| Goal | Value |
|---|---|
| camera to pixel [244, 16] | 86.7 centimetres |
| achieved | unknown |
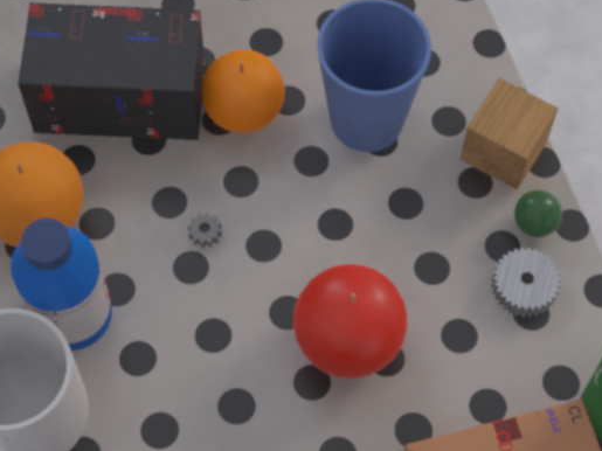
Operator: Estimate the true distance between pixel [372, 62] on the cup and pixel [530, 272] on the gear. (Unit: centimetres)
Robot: About 19.1 centimetres.
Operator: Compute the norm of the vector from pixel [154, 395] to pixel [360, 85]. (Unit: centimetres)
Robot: About 27.8 centimetres.
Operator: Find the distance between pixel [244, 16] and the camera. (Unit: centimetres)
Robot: About 110.9 centimetres.
